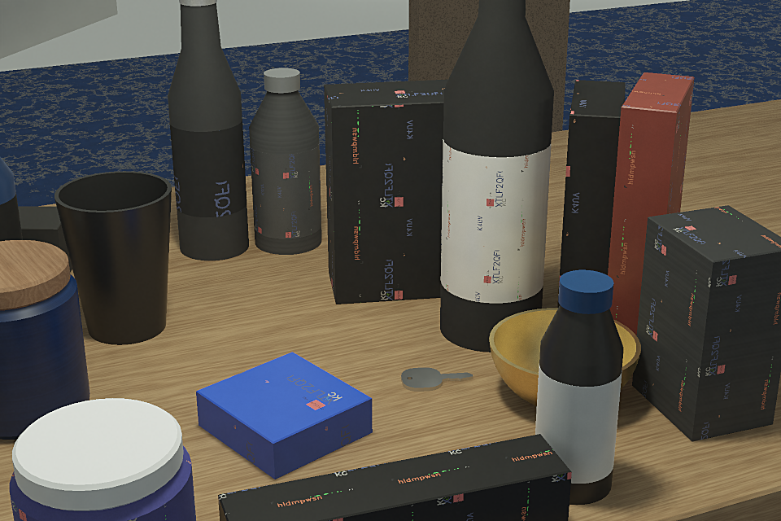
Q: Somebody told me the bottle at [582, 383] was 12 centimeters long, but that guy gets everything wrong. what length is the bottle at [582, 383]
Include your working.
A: Distance: about 69.3 cm
Opposite edges: (571, 504), (587, 270)
Size in the image = sqrt((587 - 571)^2 + (504 - 270)^2) = 235 px
Focal length: about 1200 px
Physical size = distance * size in the image / focal length = 69.3 * 235 / 1200 = 13.6 cm
